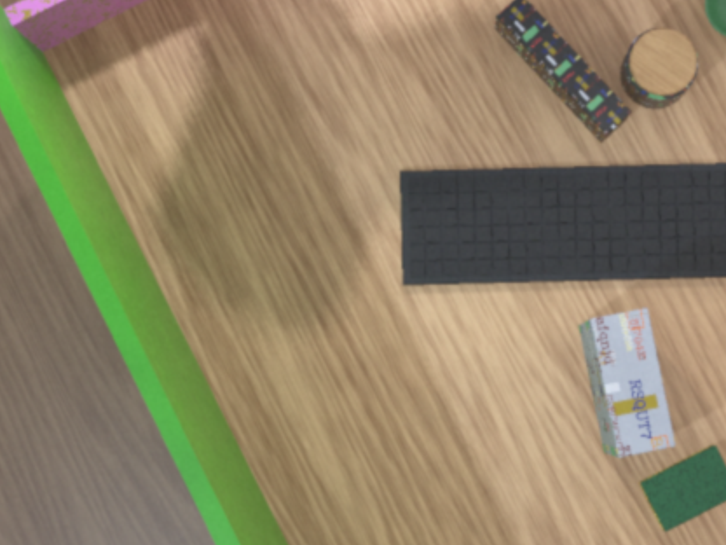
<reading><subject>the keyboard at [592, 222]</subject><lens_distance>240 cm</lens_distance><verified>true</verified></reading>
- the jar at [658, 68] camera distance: 232 cm.
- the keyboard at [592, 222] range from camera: 240 cm.
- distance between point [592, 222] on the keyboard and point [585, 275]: 5 cm.
